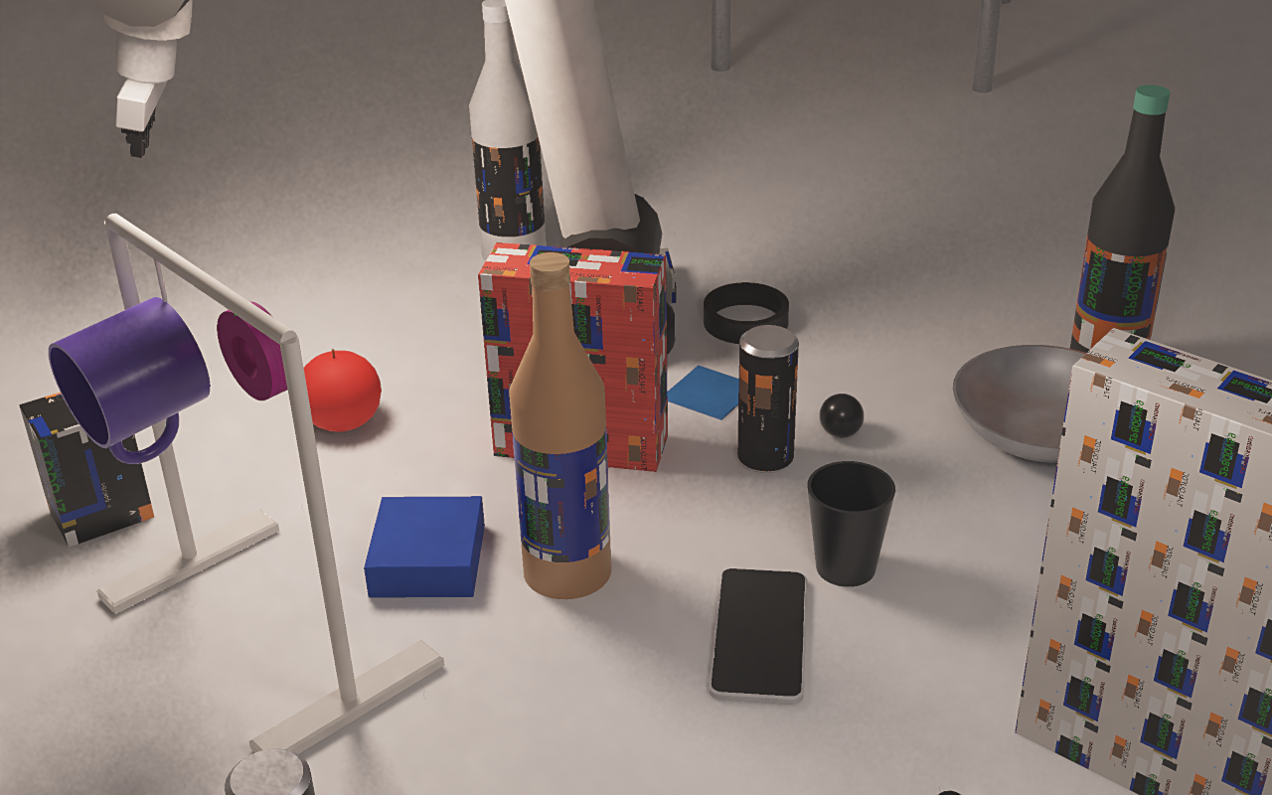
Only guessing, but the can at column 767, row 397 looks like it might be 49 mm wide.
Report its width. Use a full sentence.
Measured across, the can at column 767, row 397 comes to 51 mm.

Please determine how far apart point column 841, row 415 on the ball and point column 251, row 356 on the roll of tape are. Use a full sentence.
Taking depth into account, point column 841, row 415 on the ball and point column 251, row 356 on the roll of tape are 592 mm apart.

